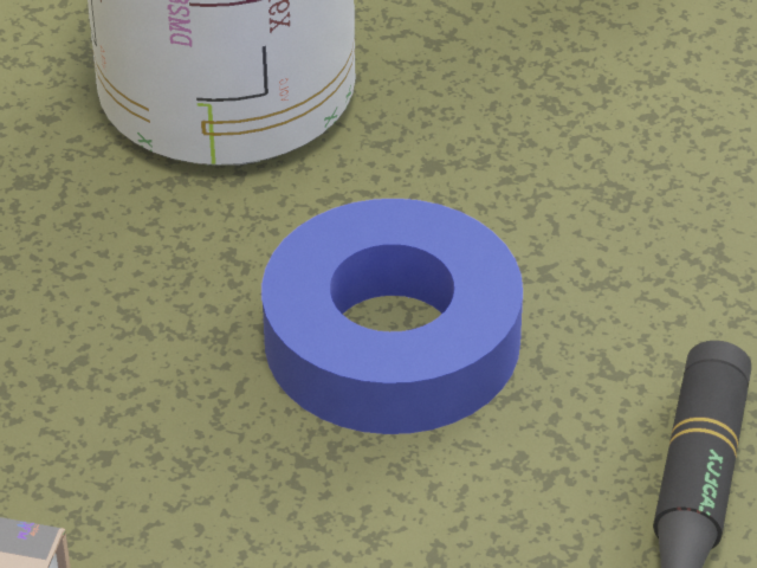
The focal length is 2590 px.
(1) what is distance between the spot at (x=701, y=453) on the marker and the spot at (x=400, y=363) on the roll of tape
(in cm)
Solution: approx 7.8 centimeters
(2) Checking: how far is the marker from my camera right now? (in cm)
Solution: Approximately 62.6 centimeters.
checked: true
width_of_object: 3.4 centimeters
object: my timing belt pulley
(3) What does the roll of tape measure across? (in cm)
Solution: roughly 6.5 centimeters
